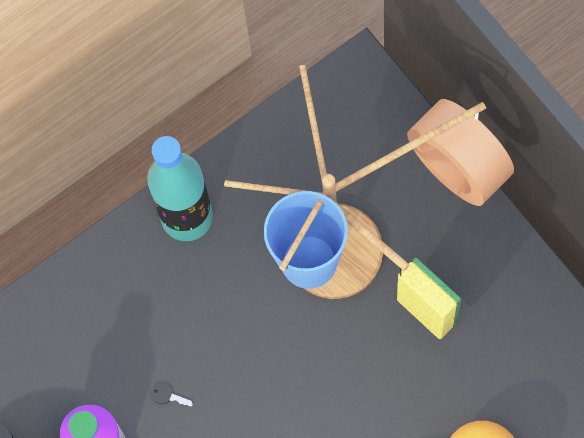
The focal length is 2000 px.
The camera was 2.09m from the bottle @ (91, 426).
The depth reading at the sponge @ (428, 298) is 2.11m.
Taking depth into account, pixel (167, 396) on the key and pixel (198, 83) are 0.94m apart.
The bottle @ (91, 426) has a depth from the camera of 2.09m.
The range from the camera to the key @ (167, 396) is 2.24m.
